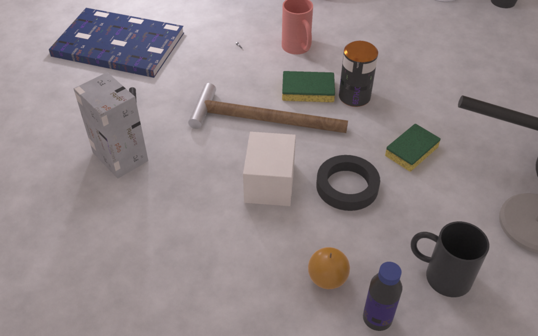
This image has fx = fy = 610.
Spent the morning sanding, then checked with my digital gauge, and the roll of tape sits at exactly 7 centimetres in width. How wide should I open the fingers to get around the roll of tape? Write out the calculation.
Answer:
Real span = 7.0 cm (given)
Answer: 7.0 cm
